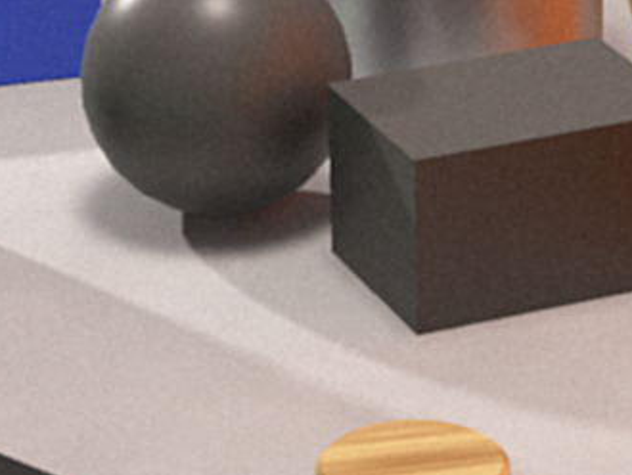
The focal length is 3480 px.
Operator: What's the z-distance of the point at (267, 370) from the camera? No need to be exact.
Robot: 78 centimeters.
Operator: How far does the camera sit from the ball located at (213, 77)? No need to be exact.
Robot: 82 centimeters.
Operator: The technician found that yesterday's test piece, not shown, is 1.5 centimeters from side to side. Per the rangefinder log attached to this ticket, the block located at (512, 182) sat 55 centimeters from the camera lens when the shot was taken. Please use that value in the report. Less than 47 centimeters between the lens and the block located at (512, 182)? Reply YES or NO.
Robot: NO.
